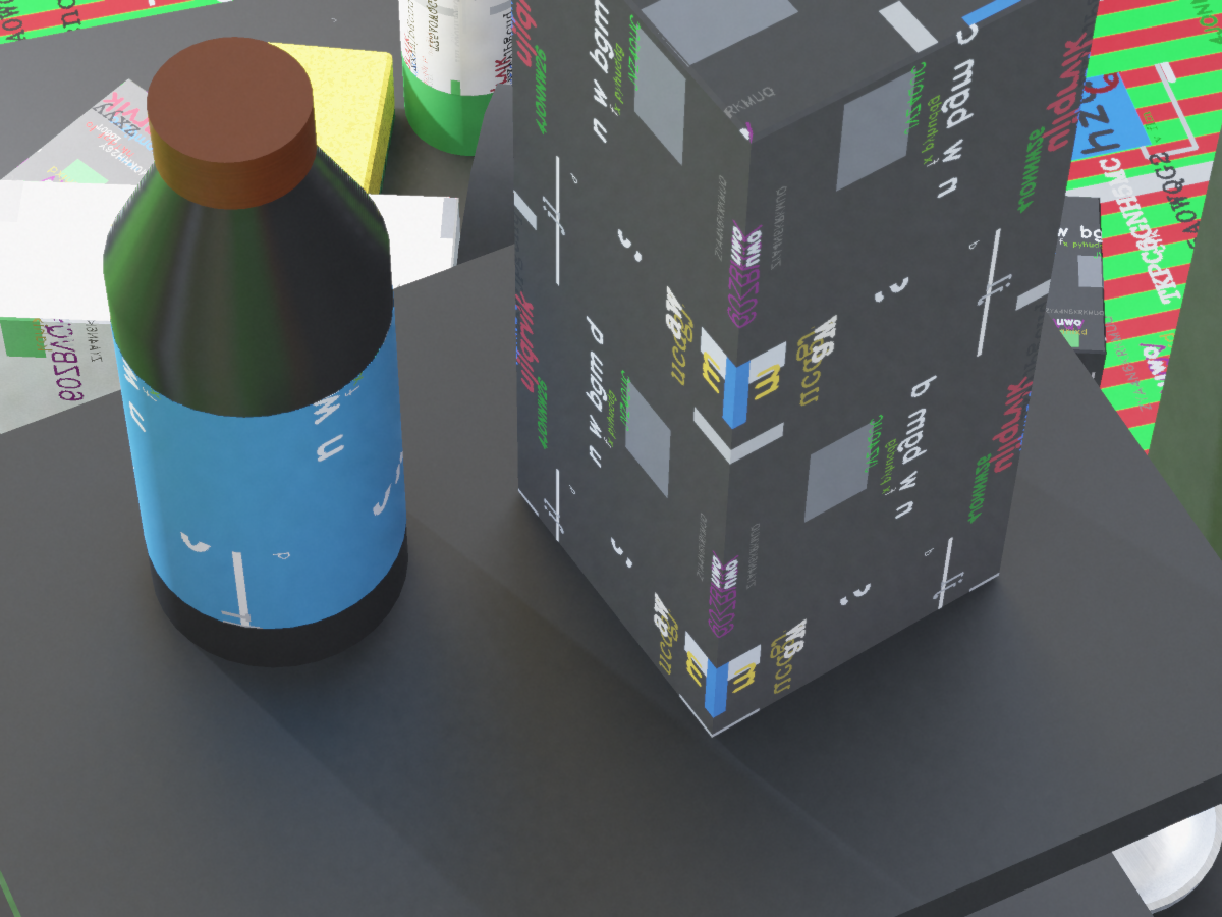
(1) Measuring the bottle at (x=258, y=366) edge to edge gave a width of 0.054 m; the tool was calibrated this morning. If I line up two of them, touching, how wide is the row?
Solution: 0.108 m
